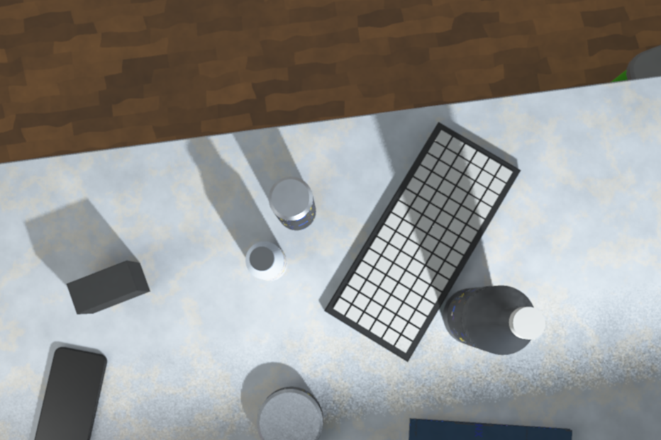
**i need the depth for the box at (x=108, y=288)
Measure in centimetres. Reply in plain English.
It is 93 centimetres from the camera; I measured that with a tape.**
93 centimetres from the camera.

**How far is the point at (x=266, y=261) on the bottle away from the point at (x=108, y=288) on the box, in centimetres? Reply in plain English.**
Straight line: 21 centimetres.

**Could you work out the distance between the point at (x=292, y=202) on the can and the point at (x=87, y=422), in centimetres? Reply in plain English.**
I get 41 centimetres.

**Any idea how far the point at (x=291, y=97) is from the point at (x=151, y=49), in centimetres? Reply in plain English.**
It comes to 40 centimetres.

